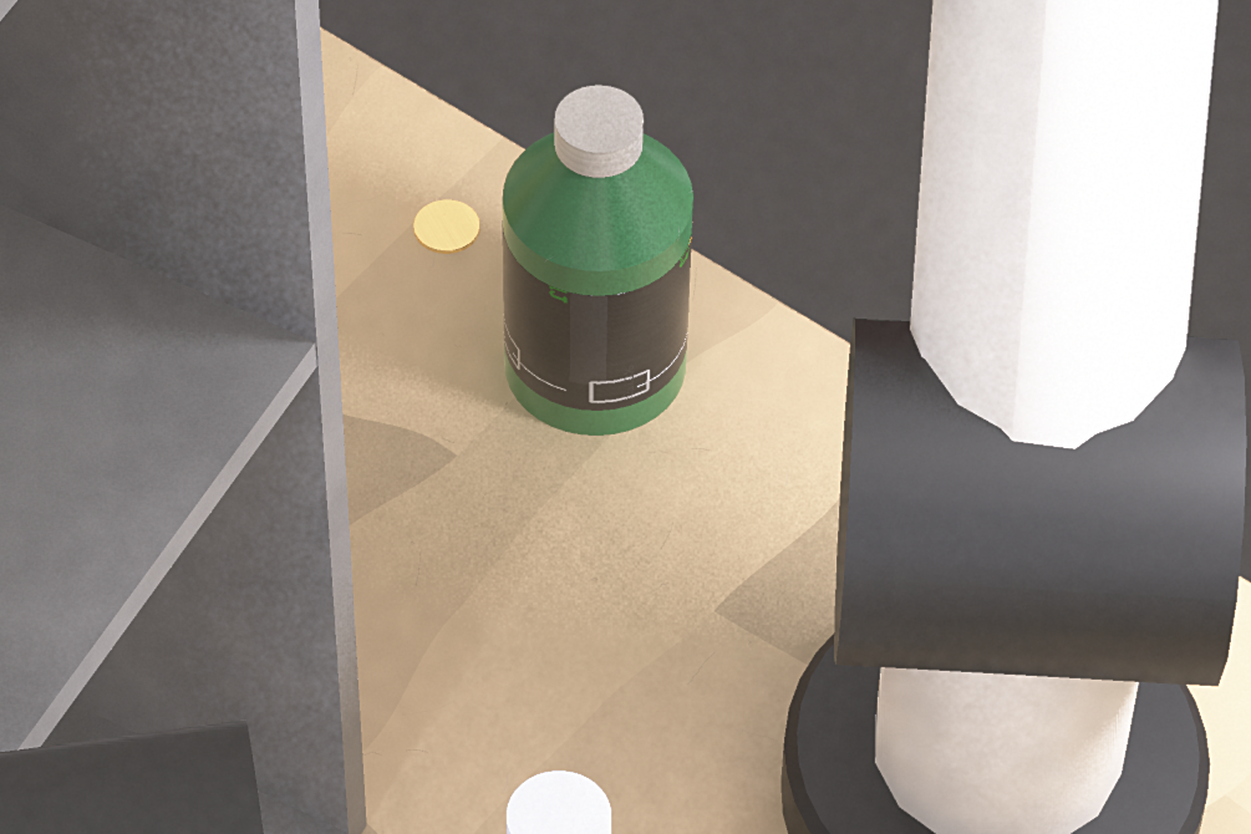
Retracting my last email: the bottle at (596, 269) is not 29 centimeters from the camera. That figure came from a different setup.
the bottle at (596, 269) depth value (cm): 153
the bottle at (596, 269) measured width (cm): 6
